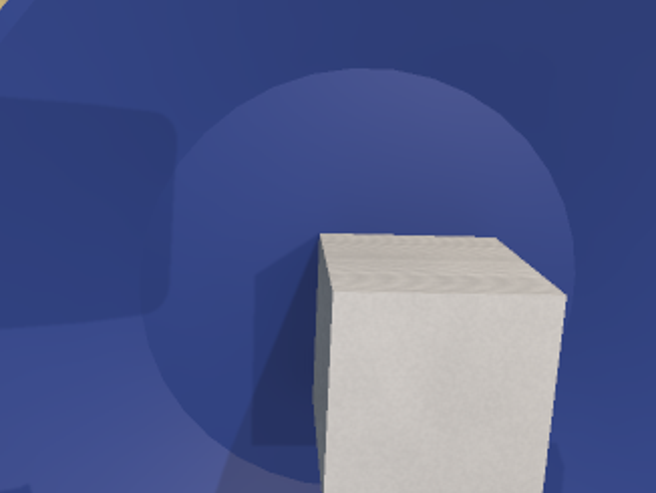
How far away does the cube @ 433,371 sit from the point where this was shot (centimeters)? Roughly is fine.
11
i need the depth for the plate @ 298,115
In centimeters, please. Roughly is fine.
13
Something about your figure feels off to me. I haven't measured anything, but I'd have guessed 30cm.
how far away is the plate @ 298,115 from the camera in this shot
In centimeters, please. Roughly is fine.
13
